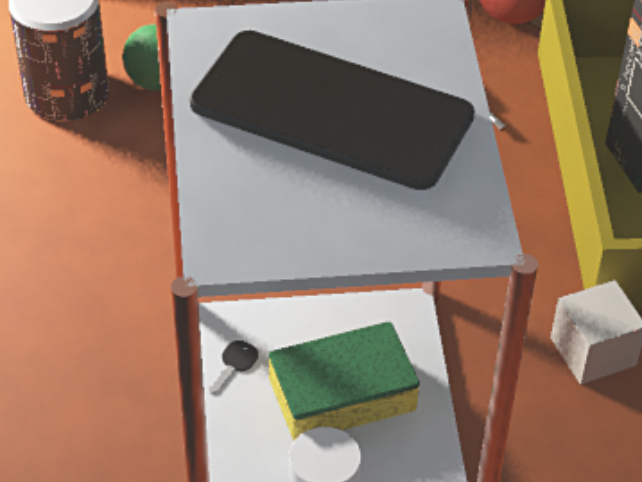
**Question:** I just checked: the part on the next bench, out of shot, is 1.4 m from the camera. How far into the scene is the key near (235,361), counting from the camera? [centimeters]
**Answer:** Somewhere near 125.9 centimetres.

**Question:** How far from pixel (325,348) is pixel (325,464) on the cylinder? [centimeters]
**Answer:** About 9.4 centimetres, straight-line.

